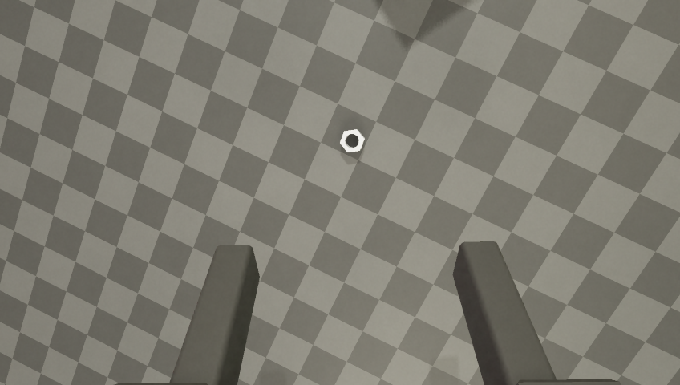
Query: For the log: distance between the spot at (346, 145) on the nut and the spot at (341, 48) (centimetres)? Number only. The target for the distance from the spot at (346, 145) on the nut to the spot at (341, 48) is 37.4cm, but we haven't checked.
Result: 4.3
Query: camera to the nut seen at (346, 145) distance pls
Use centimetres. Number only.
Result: 17.3
